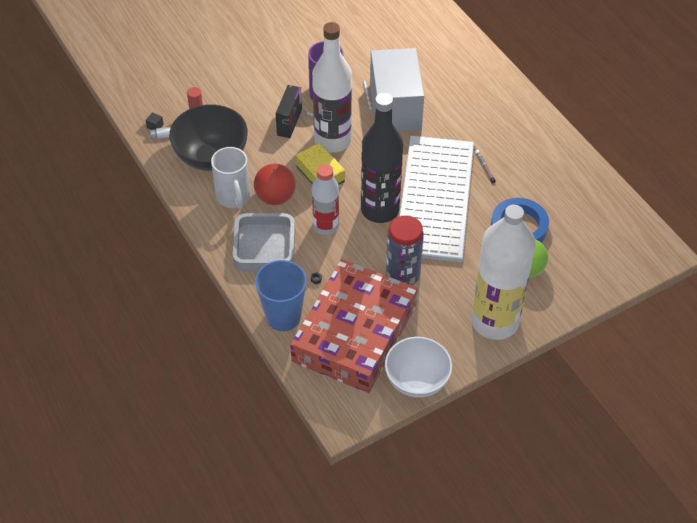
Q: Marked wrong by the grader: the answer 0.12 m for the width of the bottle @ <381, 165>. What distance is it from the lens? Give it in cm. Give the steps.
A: True span ≈ 7.3 cm
Edges: (361, 157), (401, 158)
Span in pixels = sqrt((401 - 361)^2 + (158 - 157)^2) = 40 px
Focal length ≈ 1200 px
Distance = focal length * true span / span in pixels = 1200 * 7.3 / 40 = 219.0 cm
